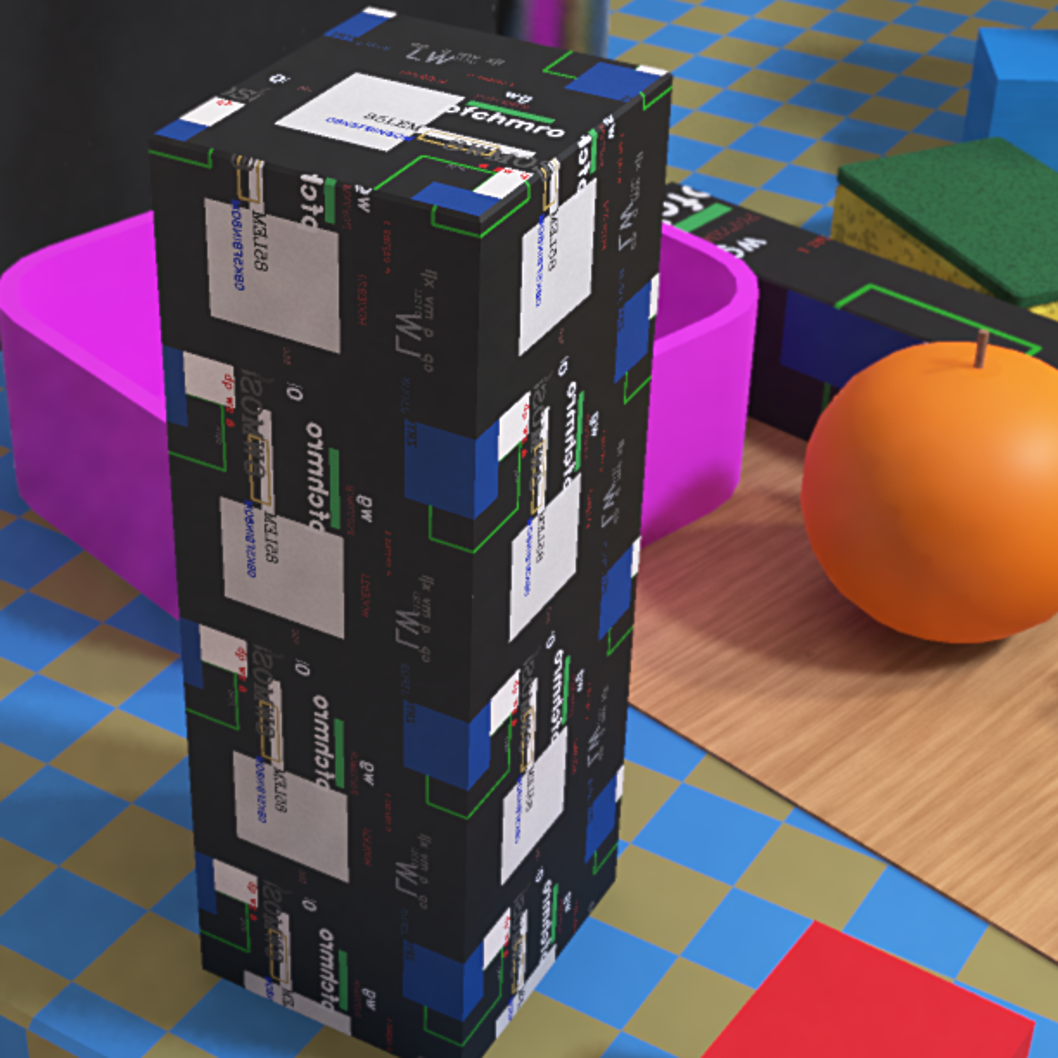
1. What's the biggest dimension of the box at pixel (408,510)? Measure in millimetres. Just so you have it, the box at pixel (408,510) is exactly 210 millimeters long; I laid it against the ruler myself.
210 millimeters.
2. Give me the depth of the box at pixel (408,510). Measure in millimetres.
390 millimeters.
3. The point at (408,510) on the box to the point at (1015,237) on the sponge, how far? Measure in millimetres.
384 millimeters.
